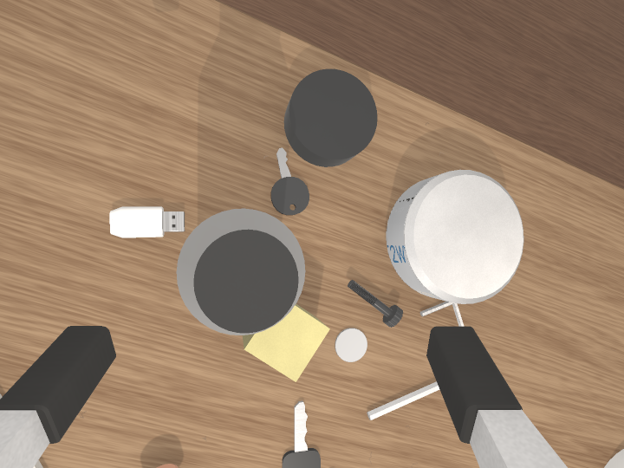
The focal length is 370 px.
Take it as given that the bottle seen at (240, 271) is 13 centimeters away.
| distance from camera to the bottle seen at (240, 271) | 13 centimeters |
